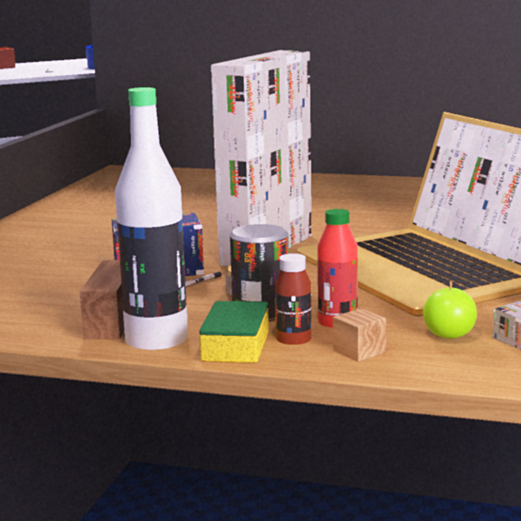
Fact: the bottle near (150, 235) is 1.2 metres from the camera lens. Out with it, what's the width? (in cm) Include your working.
Distance = 120.0 cm (your figure)
Opposite edges: (117, 220), (181, 216)
Apparent span = sqrt((181 - 117)^2 + (220 - 216)^2) = 64 px
Focal length ≈ 1040 px
Real span = distance * apparent span / focal length = 120.0 * 64 / 1040 = 7.4 cm
